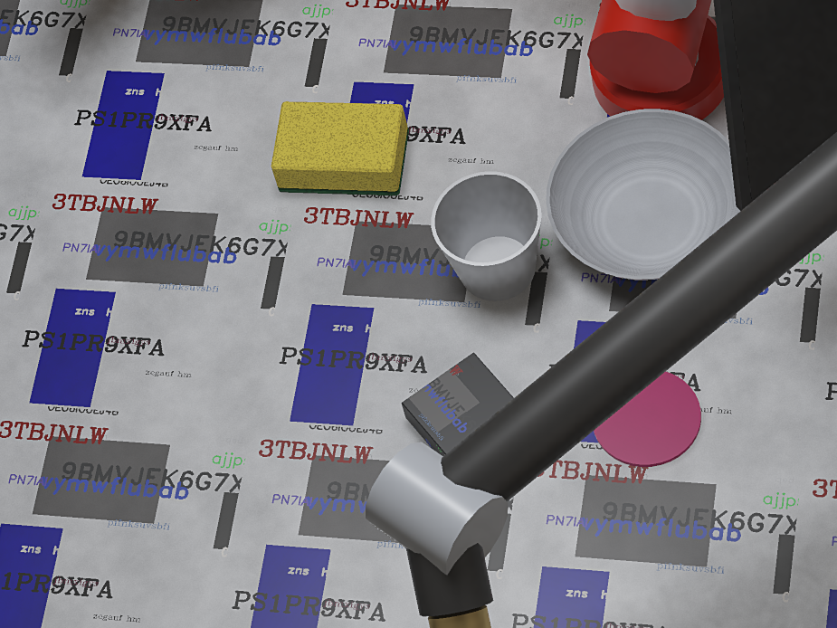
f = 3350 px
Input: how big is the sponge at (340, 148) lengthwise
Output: Around 11 cm, longest side.
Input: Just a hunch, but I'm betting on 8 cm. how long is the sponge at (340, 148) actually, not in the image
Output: Somewhere around 11 cm.
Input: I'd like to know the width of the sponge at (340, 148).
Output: I'd estimate 8 cm.
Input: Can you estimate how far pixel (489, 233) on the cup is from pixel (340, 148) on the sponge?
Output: Around 14 cm.
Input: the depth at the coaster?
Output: It's about 264 cm away.
